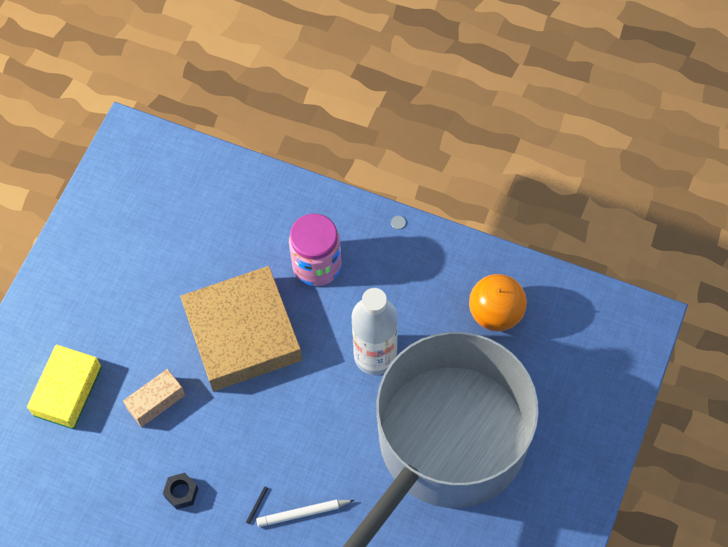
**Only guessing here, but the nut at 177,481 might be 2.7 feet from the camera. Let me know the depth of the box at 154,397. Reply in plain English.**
Measured from the camera, the box at 154,397 is 5.9 feet away.

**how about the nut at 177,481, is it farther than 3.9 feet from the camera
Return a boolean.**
true

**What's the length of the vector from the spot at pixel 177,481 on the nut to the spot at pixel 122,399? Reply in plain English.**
Measured in 3D, the distance from the spot at pixel 177,481 on the nut to the spot at pixel 122,399 is 0.5 feet.

